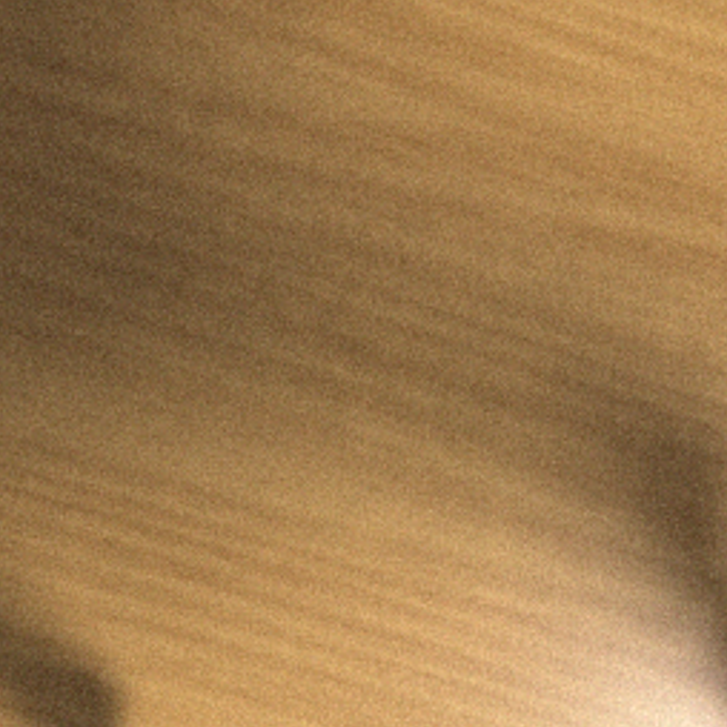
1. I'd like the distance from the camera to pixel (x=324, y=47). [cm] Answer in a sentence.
I'd estimate 13.1 cm.
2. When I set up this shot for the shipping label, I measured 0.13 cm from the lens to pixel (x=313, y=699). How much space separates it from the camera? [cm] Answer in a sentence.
Roughly 12.8 cm. The 0.13 cm figure must have the wrong number or unit.
